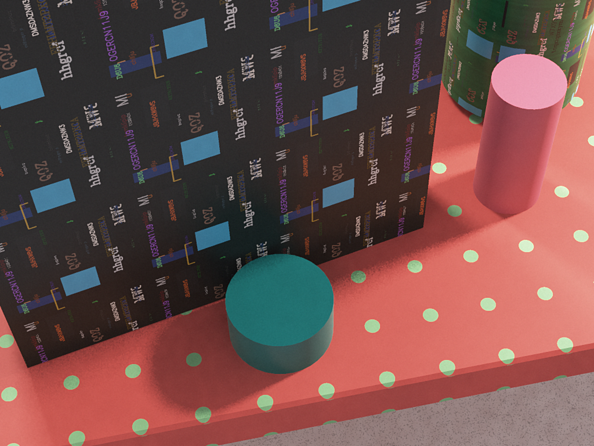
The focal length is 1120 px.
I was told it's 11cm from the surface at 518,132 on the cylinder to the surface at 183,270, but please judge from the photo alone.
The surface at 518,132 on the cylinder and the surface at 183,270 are 17.5cm apart.
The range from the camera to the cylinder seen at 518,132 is 54.3cm.
